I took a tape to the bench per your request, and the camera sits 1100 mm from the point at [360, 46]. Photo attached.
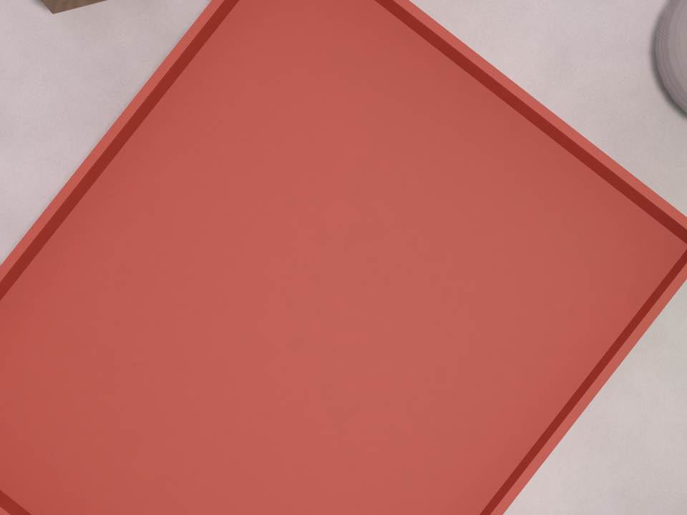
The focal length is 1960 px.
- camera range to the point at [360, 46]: 1100 mm
